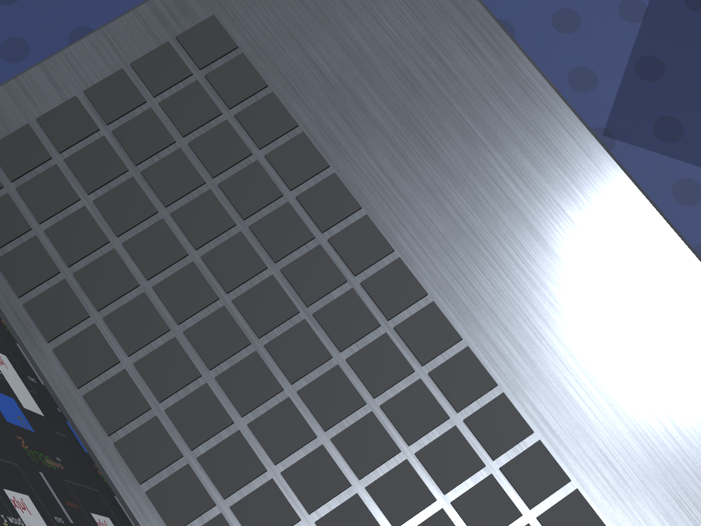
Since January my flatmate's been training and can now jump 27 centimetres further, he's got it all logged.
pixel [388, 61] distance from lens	51 centimetres
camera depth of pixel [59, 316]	47.4 centimetres
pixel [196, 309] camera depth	47.4 centimetres
